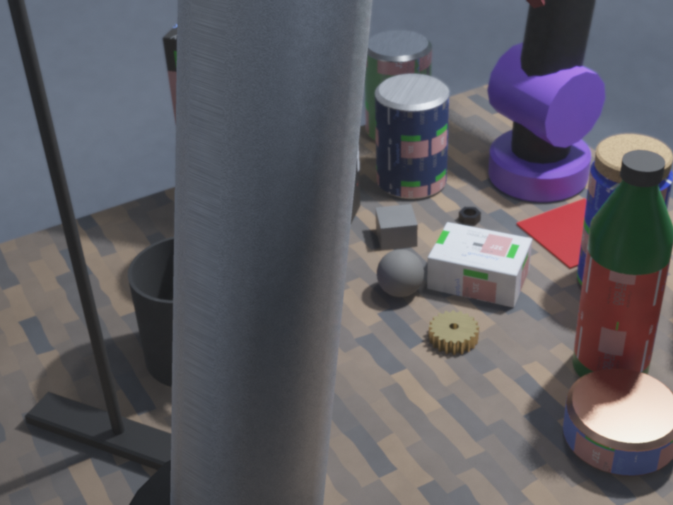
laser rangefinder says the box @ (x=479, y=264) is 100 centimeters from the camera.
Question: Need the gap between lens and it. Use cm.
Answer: 100 centimeters

